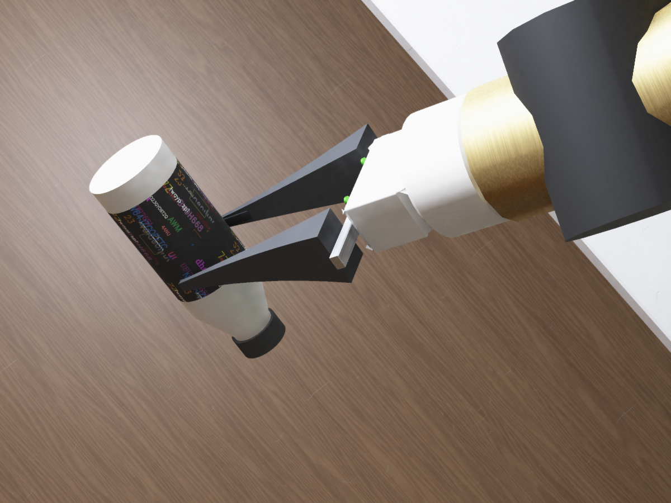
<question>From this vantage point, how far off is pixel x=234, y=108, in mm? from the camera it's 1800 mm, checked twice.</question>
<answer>1800 mm</answer>
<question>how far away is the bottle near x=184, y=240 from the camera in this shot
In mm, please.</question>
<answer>~854 mm</answer>
